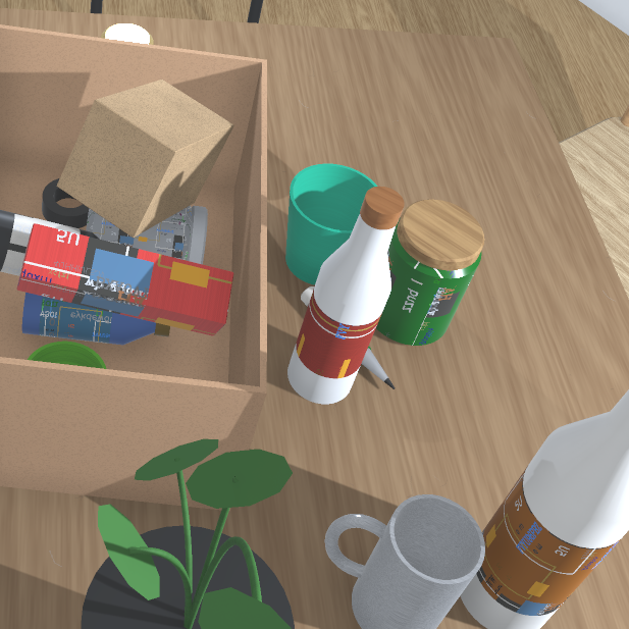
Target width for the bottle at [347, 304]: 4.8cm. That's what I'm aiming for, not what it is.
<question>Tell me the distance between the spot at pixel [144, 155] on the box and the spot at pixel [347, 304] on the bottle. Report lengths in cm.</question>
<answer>20.3cm.</answer>
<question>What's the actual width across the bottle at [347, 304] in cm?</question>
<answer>5.6cm.</answer>
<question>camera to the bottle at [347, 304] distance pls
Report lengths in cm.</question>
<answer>85.5cm.</answer>
